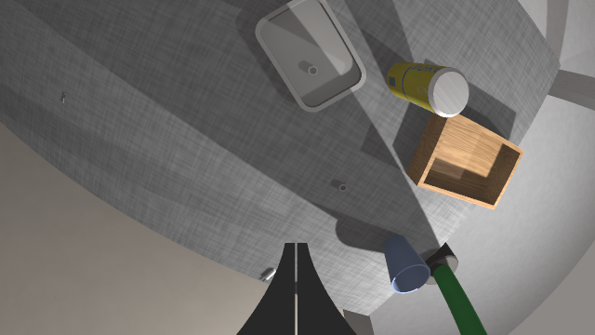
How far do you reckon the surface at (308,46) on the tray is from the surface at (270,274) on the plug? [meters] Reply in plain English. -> I'd say 0.408 meters.
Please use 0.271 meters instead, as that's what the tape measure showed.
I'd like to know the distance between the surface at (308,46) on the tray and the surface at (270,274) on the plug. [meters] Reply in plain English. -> It comes to 0.271 meters.
